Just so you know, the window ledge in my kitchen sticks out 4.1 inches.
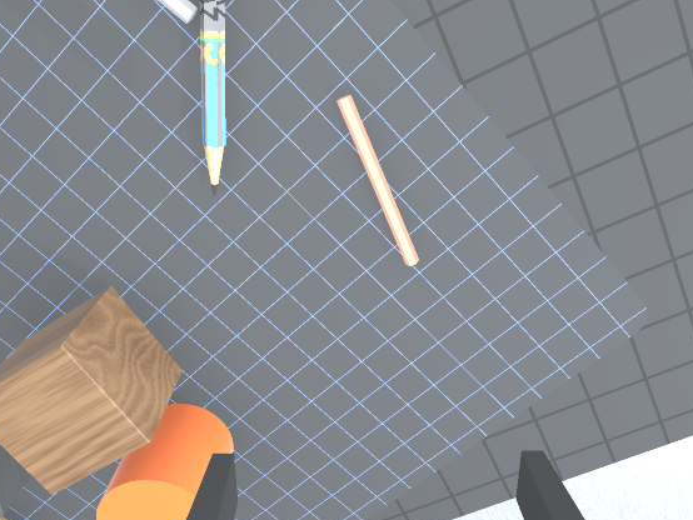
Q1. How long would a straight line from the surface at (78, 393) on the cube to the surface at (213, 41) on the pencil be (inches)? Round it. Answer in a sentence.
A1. A straight line from the surface at (78, 393) on the cube to the surface at (213, 41) on the pencil would be 5 inches long.

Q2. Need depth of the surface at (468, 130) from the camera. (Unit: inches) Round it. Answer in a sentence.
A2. The depth of the surface at (468, 130) is 9 inches.

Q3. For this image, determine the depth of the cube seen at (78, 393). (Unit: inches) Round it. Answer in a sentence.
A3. Seen from the camera, the cube seen at (78, 393) lies at a depth of 8 inches.

